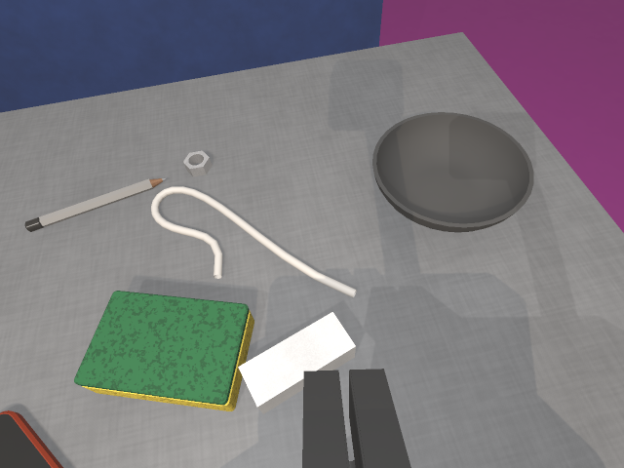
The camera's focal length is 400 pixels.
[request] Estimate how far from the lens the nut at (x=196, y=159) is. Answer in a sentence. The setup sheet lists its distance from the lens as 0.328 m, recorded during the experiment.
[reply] Measured from the camera, the nut at (x=196, y=159) is 0.328 m away.
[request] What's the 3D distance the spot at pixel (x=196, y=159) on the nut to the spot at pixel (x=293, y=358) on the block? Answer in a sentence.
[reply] Going straight from the spot at pixel (x=196, y=159) on the nut to the spot at pixel (x=293, y=358) on the block covers 0.191 m.
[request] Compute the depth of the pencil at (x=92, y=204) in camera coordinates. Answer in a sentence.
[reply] The camera is separated from the pencil at (x=92, y=204) by 0.303 m.
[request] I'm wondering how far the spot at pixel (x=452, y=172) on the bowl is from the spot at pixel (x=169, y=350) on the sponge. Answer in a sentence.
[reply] A straight line from the spot at pixel (x=169, y=350) on the sponge to the spot at pixel (x=452, y=172) on the bowl would be 0.235 m long.
